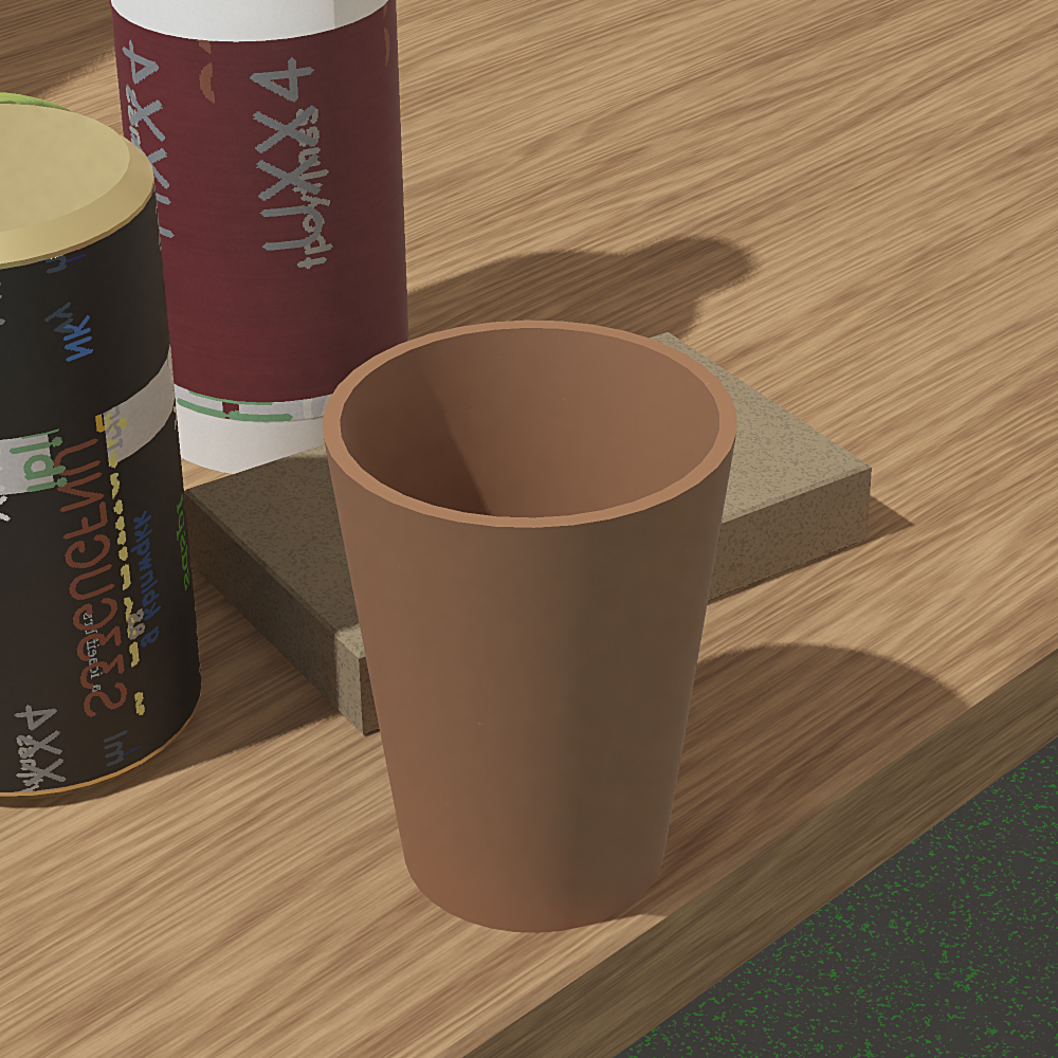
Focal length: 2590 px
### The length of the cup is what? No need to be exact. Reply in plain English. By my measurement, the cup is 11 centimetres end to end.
Along its longest axis, the cup measures 11 centimetres.

